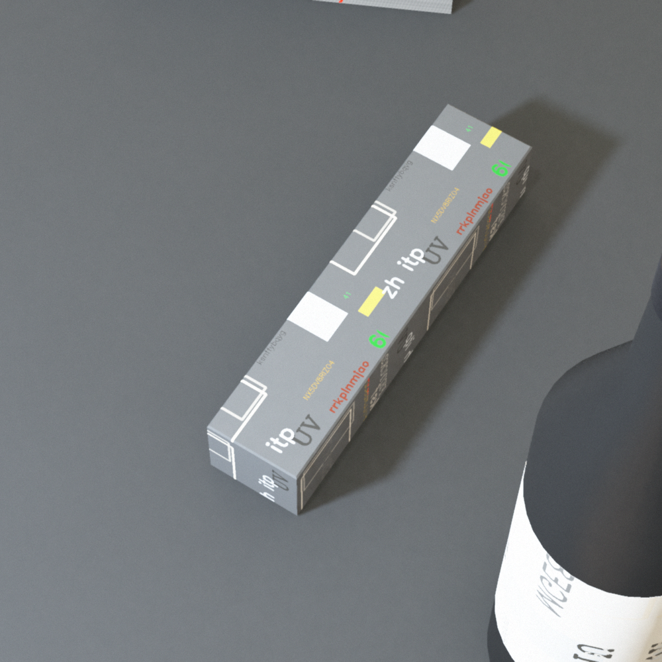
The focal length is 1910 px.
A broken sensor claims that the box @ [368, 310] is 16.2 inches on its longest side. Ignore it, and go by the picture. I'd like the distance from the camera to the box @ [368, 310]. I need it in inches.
Looks like 32.1 inches.
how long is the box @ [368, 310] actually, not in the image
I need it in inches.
7.8 inches, roughly.
